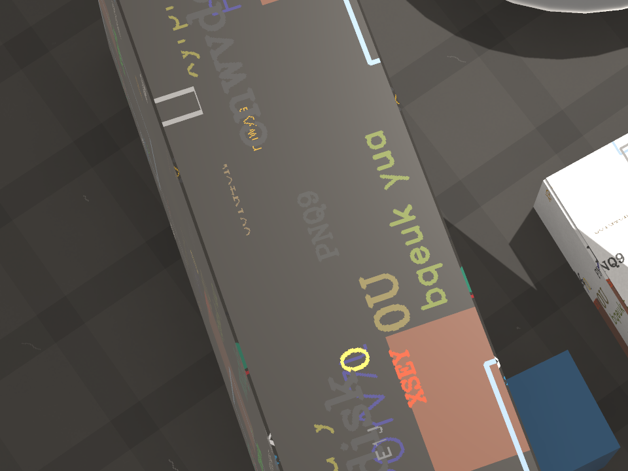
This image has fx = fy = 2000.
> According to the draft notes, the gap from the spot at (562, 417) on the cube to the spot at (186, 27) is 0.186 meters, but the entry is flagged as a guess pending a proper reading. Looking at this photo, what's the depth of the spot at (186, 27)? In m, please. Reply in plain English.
I'd estimate 0.541 meters.
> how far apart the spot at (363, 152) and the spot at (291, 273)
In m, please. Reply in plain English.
It's about 0.038 meters.
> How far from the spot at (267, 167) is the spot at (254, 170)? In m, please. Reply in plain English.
The distance is about 0.004 meters.
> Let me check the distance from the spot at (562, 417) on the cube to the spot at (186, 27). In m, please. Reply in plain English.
Looks like 0.184 meters.
